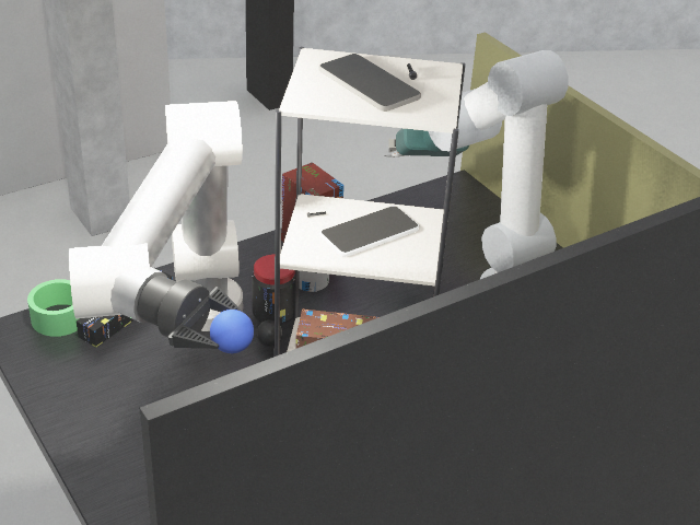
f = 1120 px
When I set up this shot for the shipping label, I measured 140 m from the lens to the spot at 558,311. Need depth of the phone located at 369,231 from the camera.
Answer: Roughly 170.5 cm.
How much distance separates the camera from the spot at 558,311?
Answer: I think there's been a mix-up: it looks like 137.6 cm, not 140 m.
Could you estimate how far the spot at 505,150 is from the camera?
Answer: Roughly 185.1 cm.
